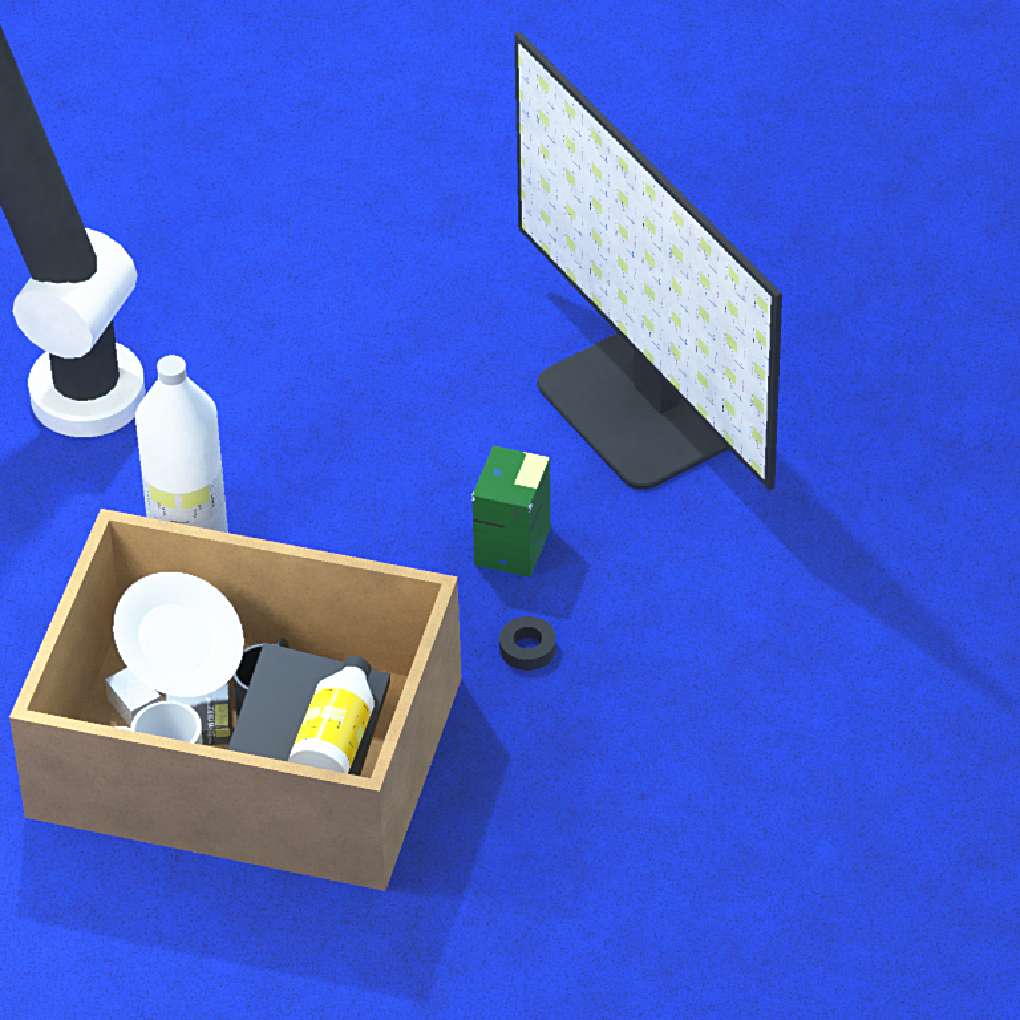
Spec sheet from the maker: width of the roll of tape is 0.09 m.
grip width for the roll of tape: 0.09 m.
